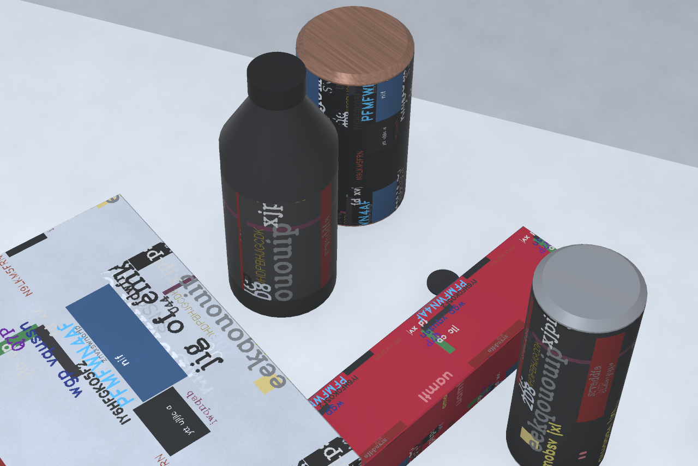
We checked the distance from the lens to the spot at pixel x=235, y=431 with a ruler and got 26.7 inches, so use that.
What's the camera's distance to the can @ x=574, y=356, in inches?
around 25.5 inches
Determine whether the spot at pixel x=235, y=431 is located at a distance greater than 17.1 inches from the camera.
yes
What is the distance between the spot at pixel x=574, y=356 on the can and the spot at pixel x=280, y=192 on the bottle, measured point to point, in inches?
around 7 inches
